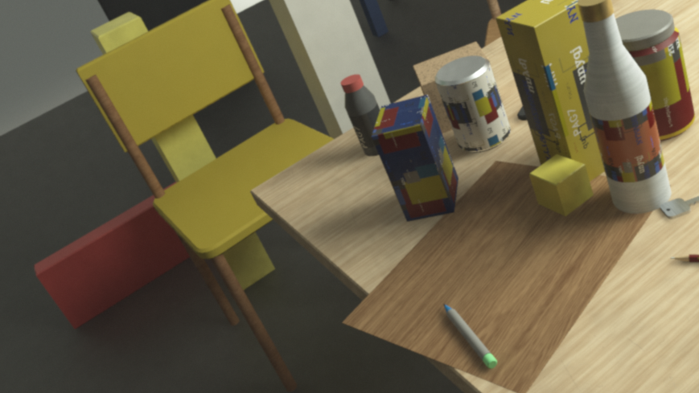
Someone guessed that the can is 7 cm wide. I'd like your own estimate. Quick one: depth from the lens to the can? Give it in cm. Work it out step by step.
Physical size ~ 7.2 cm
Opposite edges: (446, 113), (500, 95)
Size in the image = sqrt((500 - 446)**2 + (113 - 95)**2) = 57 px
Focal length ~ 750 px
Depth = focal length * physical size / size in the image = 750 * 7.2 / 57 = 94.7 cm
